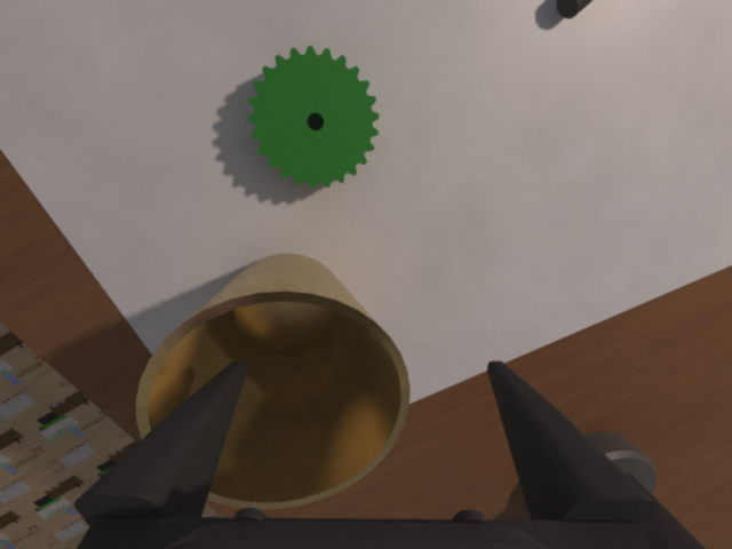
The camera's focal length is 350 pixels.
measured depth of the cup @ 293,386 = 163 mm
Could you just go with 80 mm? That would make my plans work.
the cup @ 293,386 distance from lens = 163 mm
